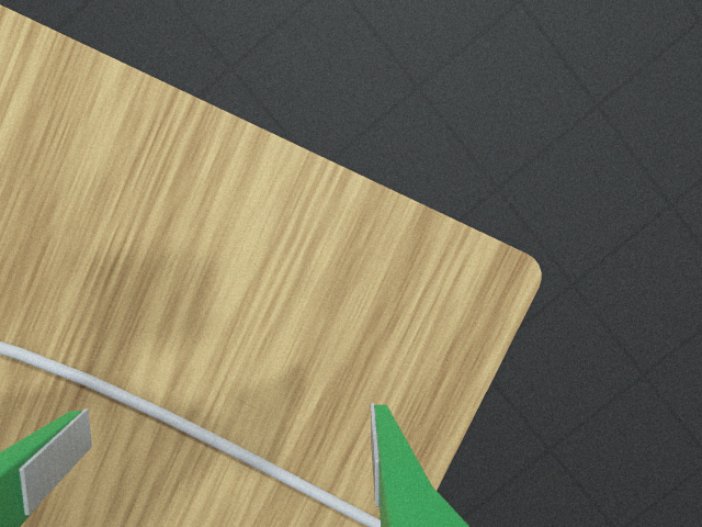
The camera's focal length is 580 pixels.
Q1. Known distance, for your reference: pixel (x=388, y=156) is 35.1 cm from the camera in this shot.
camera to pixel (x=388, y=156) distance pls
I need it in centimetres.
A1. No need to estimate: it's 35.1 cm.

